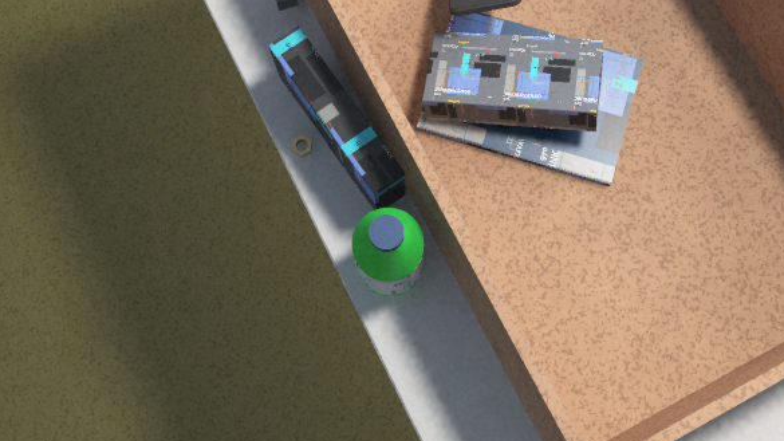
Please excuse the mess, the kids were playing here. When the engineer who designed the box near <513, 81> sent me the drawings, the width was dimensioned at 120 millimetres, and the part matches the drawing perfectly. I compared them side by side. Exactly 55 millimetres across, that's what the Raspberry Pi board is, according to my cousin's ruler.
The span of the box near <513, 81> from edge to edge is 120 millimetres.
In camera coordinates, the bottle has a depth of 1198 millimetres.
